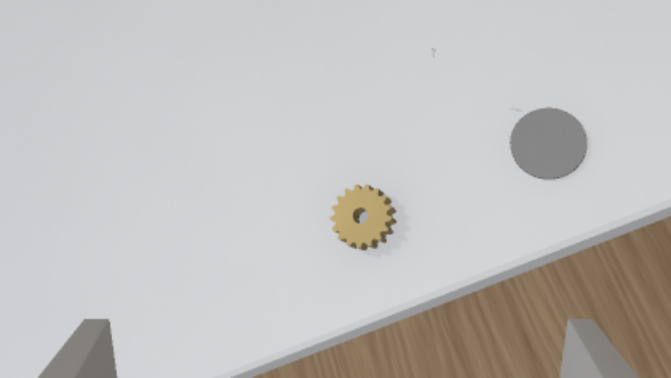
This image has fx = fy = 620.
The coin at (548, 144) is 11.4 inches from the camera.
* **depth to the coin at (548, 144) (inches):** 11.4
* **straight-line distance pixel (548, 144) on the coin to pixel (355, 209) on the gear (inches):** 3.8
